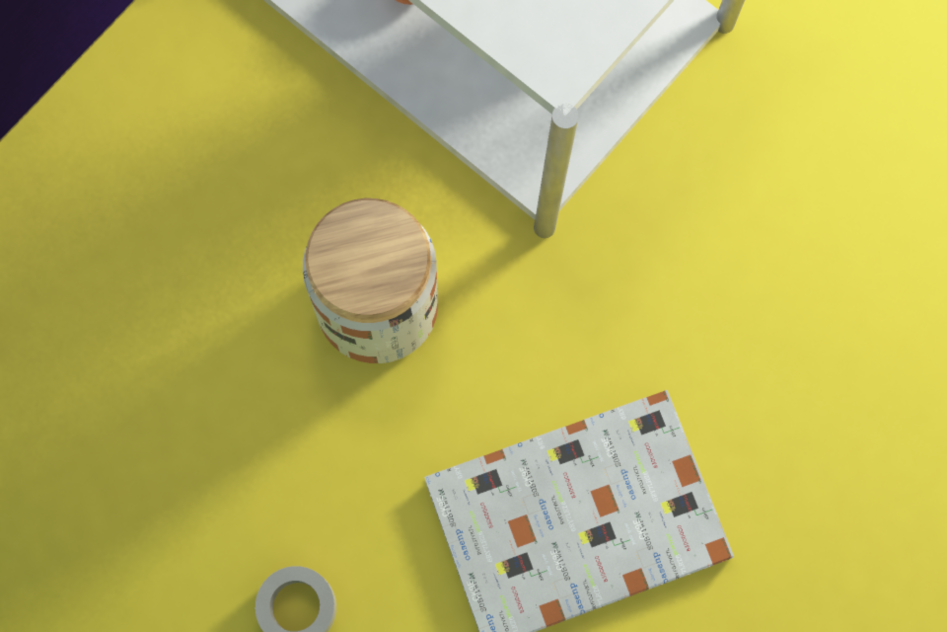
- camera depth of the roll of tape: 39 inches.
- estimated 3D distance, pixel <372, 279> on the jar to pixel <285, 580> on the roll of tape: 8 inches.
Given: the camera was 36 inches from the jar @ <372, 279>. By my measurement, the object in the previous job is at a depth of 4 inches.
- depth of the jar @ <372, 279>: 36 inches.
